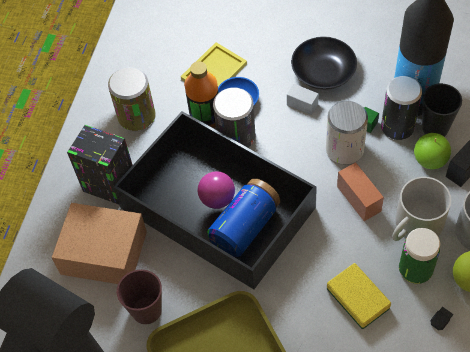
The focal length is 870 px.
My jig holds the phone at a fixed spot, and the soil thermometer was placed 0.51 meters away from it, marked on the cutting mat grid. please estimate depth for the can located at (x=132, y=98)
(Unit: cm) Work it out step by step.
True span: about 7.1 cm
Edges: (113, 104), (150, 93)
Span in pixels = sqrt((150 - 113)^2 + (104 - 93)^2) = 39 px
Depth = focal length * true span / span in pixels = 870 * 7.1 / 39 = 158.4 cm
